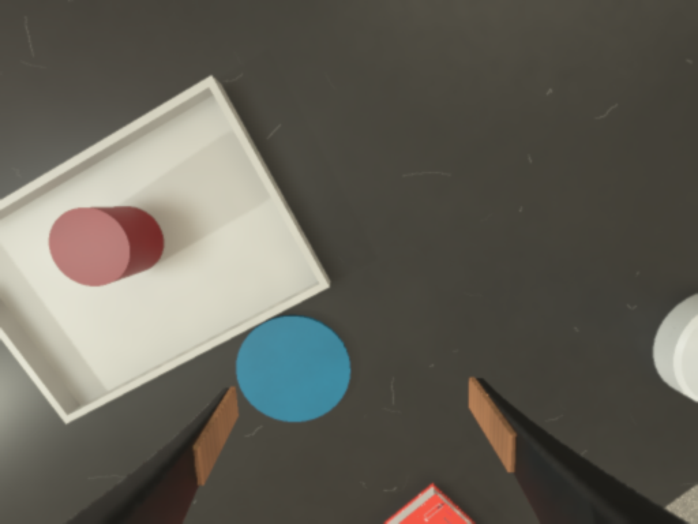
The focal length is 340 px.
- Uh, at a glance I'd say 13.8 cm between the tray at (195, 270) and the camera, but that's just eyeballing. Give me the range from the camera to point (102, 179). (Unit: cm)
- around 24.4 cm
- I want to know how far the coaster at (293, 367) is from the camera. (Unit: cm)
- around 27 cm
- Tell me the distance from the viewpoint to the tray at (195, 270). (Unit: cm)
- around 25.6 cm
